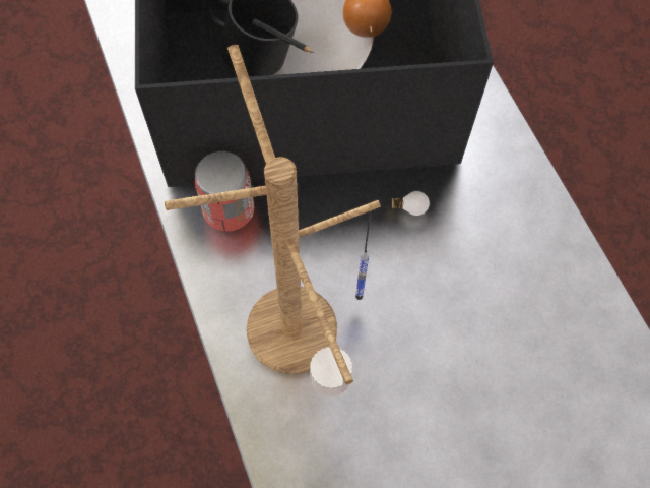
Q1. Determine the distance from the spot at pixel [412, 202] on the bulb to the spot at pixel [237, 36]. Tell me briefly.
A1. Straight line: 30.9cm.

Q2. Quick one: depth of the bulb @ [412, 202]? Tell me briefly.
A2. About 104.3cm.

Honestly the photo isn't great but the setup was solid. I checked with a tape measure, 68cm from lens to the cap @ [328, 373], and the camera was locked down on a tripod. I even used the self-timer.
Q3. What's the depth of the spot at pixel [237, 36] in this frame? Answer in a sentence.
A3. The depth is 102cm.

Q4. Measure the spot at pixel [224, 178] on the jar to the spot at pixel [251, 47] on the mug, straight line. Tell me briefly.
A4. 18.1cm

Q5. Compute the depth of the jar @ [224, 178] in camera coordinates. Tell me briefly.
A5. 97.2cm from the camera.

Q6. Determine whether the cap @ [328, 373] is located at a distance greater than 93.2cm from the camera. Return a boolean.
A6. False

